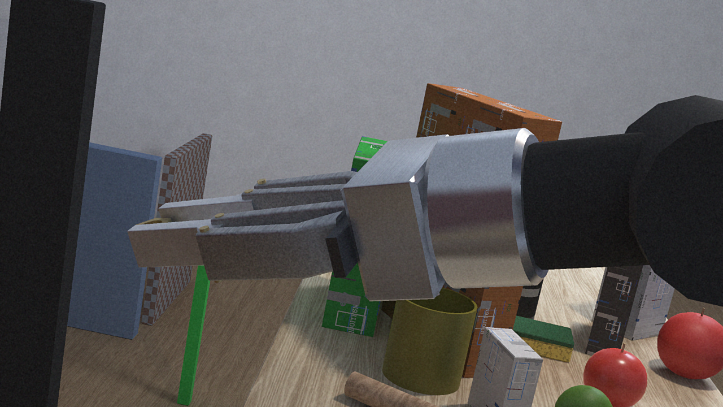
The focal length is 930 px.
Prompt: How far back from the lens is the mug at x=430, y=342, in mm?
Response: 926

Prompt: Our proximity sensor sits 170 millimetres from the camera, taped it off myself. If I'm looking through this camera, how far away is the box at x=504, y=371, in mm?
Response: 867

